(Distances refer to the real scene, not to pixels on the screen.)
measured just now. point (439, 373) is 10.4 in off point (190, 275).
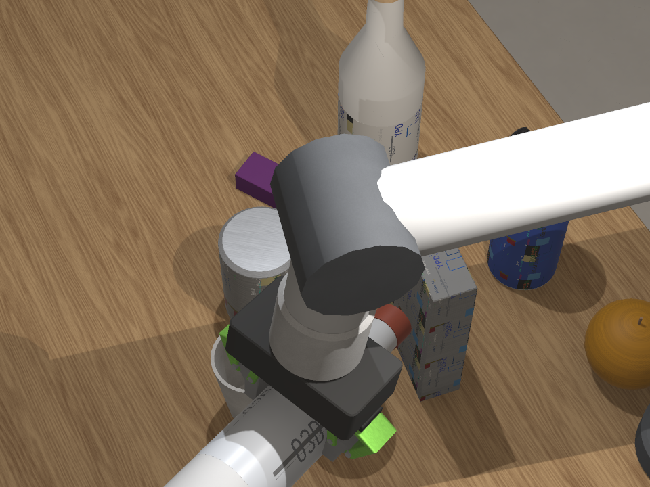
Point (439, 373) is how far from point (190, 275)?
It's 10.4 in.
